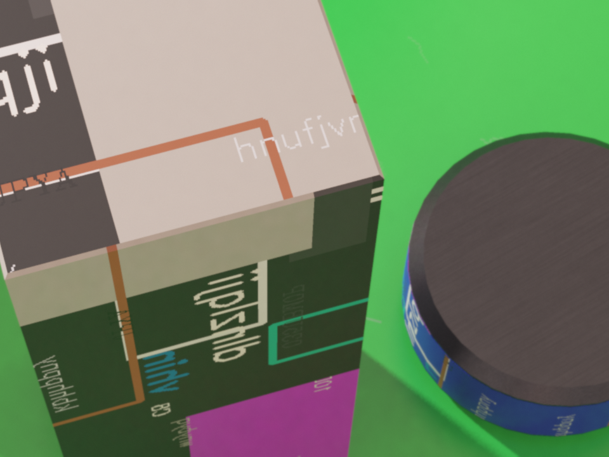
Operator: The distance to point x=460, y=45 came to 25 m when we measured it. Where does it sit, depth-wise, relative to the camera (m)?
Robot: Roughly 0.59 m. The 25 m figure must have the wrong number or unit.
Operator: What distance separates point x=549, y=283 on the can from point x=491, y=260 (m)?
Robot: Just about 0.017 m.
